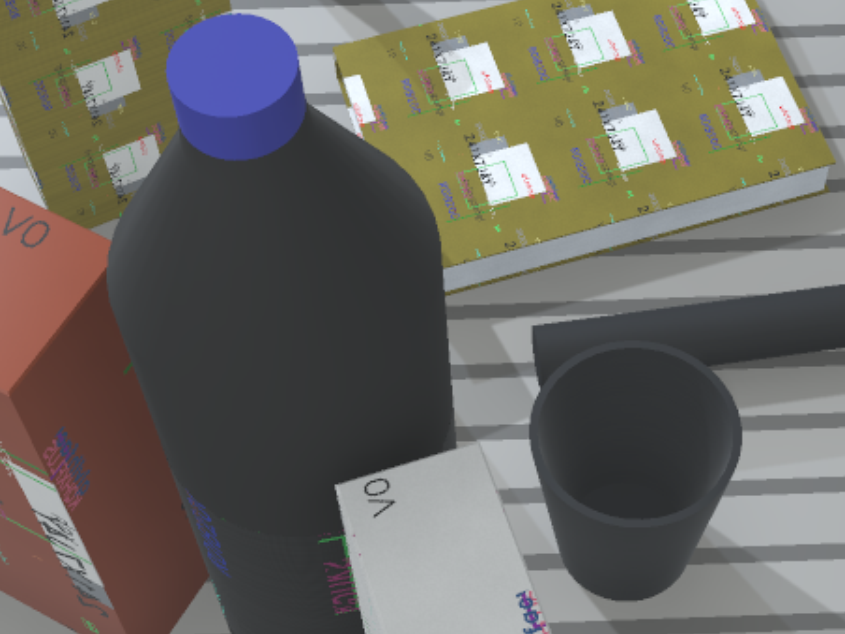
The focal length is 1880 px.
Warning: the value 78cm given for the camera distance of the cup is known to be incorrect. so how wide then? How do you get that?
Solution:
Depth ≈ 62.6 cm
Edge pixels: (545, 493), (741, 438)
Apparent span = √((741 − 545)² + (493 − 438)²) = 204 px
True span = depth × apparent span / focal length = 62.6 × 204 / 1880 = 6.8 cm
